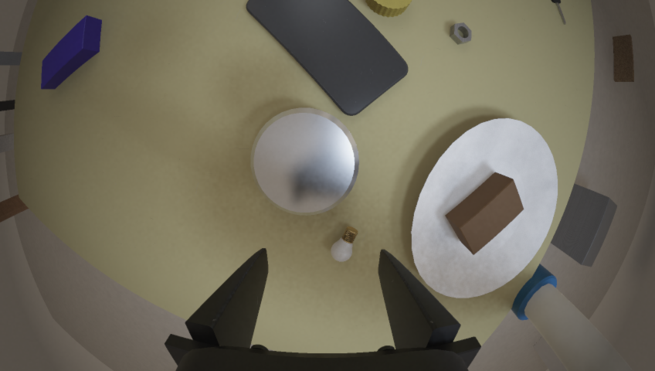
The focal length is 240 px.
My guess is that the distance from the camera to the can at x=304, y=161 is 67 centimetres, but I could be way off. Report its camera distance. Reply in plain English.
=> Around 17.8 centimetres.
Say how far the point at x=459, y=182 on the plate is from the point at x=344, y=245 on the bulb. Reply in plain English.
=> Approximately 12.8 centimetres.
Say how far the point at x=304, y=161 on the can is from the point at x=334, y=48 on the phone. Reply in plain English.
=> It comes to 10 centimetres.
